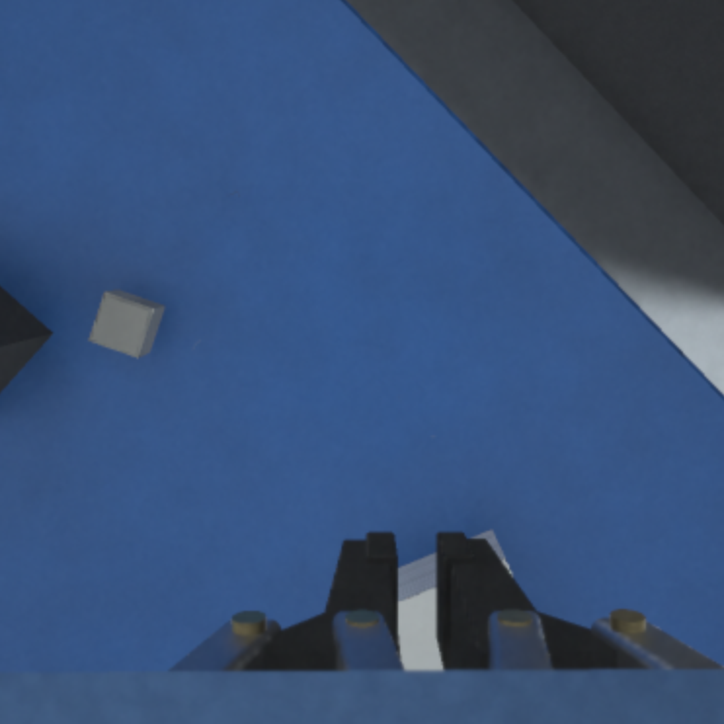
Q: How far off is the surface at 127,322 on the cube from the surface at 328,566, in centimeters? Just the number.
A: 13.2
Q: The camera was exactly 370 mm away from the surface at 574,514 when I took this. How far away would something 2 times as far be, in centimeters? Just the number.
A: 74
